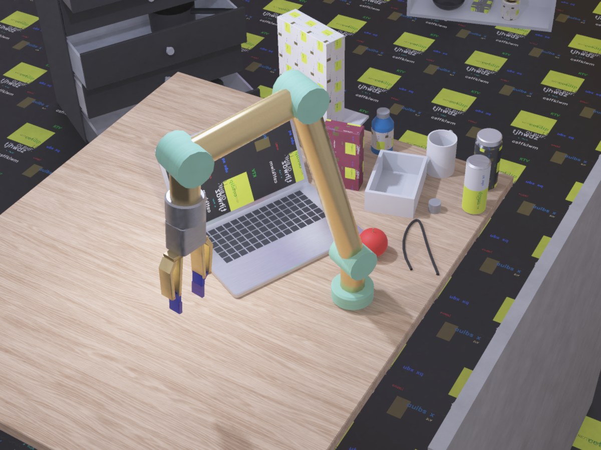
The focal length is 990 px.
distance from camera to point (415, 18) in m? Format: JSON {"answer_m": 4.21}
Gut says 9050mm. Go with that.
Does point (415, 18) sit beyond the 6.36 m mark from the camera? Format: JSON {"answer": false}
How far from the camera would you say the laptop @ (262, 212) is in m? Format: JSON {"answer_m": 2.22}
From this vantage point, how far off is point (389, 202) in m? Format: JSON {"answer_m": 2.2}
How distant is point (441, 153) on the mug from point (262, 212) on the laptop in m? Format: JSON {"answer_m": 0.43}
